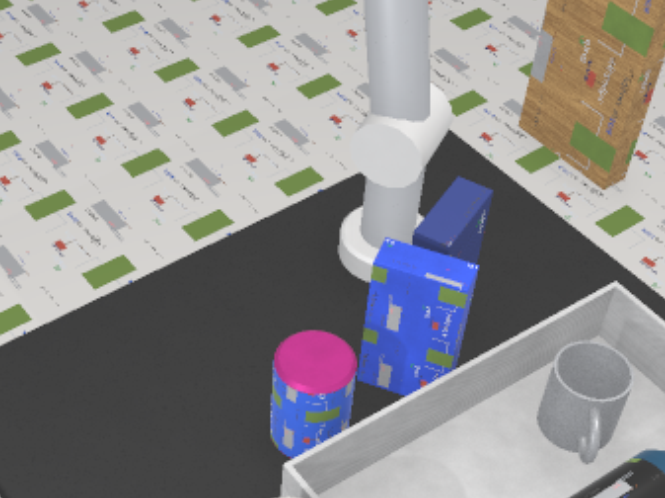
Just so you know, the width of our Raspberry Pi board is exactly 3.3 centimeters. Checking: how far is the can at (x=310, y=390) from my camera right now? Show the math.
Physical size: about 7.0 cm
Edges: (273, 392), (352, 396)
Size in pixels = sqrt((352 - 273)^2 + (396 - 392)^2) = 79 px
Focal length: about 1230 px
Depth = focal length * physical size / size in pixels = 1230 * 7.0 / 79 = 109.0 cm
